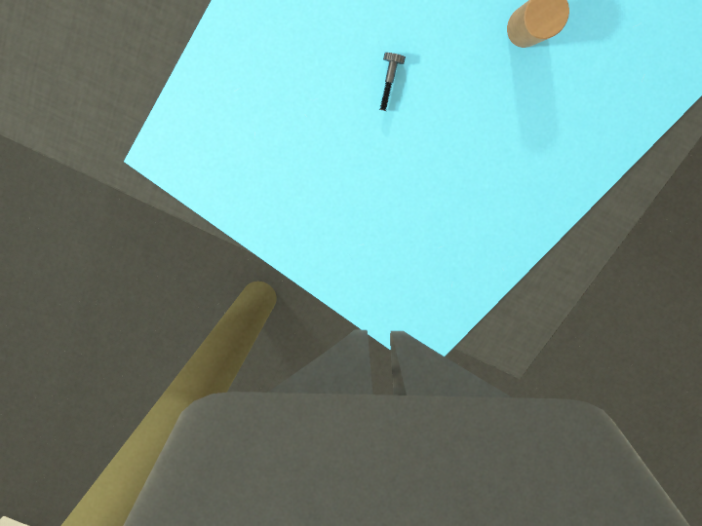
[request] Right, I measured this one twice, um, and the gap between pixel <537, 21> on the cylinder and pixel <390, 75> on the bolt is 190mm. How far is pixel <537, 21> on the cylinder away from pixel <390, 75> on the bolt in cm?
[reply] 19 centimeters
